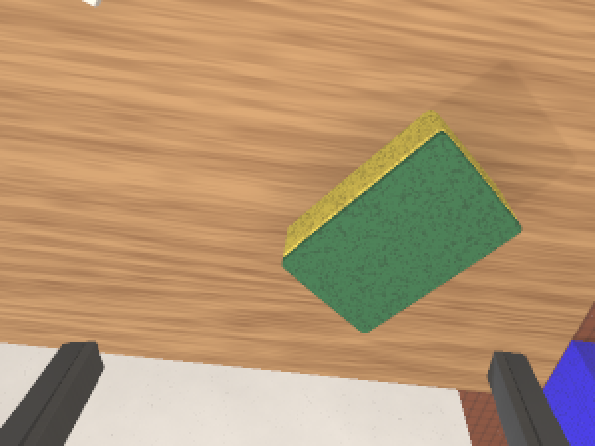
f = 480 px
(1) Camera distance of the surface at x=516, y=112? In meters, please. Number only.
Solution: 0.239
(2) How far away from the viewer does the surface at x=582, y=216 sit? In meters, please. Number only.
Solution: 0.265
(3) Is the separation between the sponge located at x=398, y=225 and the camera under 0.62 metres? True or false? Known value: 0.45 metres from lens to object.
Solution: True.
